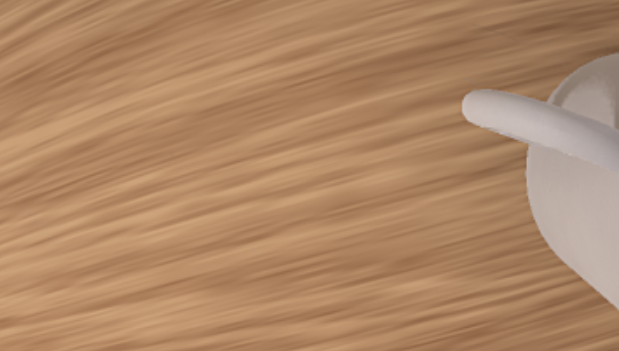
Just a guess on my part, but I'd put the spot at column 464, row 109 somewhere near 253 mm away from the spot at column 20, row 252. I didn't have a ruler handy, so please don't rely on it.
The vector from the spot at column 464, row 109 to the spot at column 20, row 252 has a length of 187 mm.
